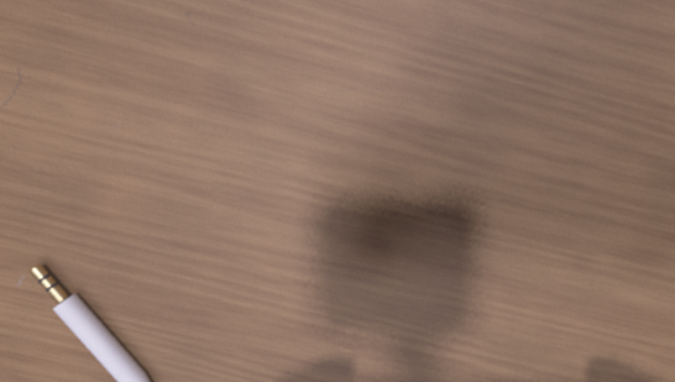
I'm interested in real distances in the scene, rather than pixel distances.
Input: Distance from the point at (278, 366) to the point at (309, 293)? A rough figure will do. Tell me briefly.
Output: Approximately 3cm.
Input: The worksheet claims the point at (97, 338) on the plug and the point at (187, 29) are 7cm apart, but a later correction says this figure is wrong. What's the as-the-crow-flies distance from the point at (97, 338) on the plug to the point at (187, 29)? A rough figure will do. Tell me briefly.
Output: Close to 10cm.
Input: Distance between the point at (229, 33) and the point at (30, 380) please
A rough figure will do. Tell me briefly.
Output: Estimated: 14cm.
